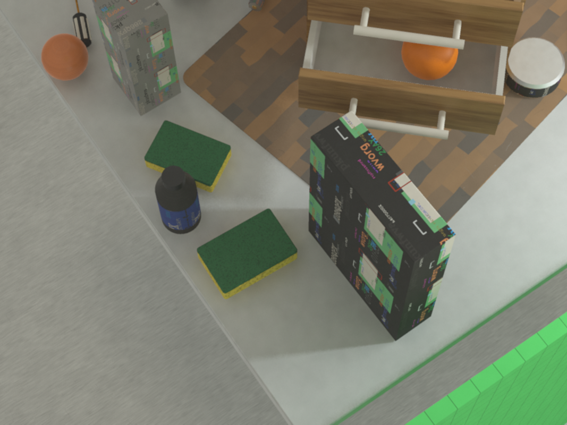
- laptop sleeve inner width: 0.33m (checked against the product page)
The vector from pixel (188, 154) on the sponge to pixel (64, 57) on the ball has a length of 0.22m.
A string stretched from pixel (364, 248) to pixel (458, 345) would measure 1.09m.
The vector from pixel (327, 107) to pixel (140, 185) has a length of 0.33m.
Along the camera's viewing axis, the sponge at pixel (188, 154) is 1.7m out.
